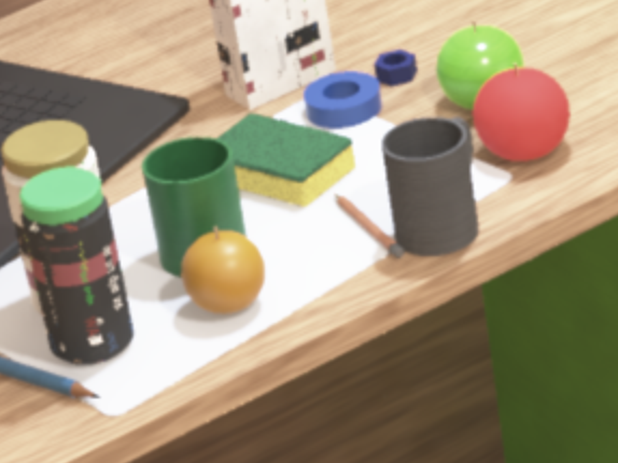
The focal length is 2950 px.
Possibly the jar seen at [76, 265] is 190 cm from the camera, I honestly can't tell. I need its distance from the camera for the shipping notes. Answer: Roughly 216 cm
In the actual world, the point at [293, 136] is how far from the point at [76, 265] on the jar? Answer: Roughly 31 cm
